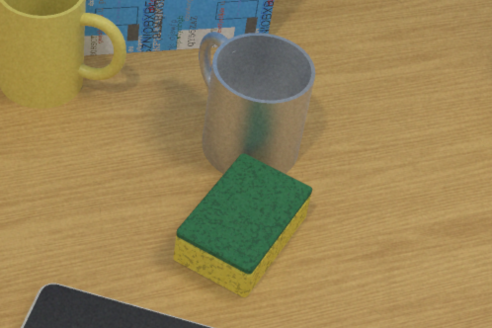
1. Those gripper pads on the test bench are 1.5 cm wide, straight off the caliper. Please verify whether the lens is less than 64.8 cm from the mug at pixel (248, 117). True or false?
False
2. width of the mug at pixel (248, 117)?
Roughly 7.8 cm
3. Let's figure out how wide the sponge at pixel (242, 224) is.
Roughly 6.7 cm
